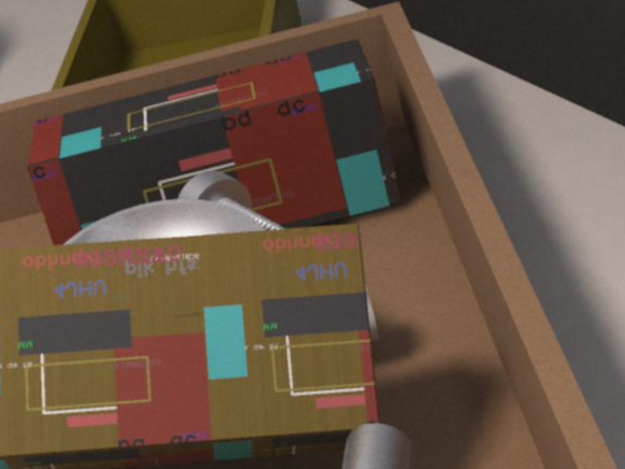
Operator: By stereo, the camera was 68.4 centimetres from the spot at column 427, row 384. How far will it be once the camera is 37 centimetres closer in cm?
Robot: Going by the figure you gave, it's 31.4 centimetres.
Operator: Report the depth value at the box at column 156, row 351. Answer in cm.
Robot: Depth: 59.8 centimetres.
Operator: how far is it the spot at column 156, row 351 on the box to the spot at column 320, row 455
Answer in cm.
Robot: I get 9.7 centimetres.
